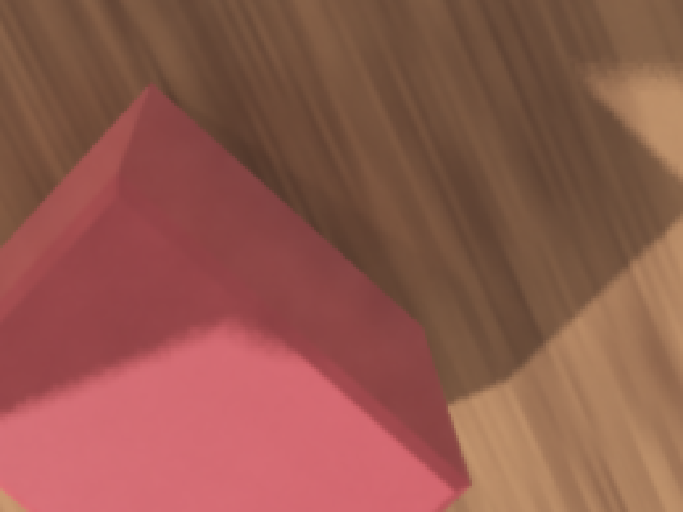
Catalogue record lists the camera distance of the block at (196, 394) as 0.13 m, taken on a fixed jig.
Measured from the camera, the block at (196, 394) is 0.13 m away.
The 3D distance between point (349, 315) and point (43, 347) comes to 0.04 m.
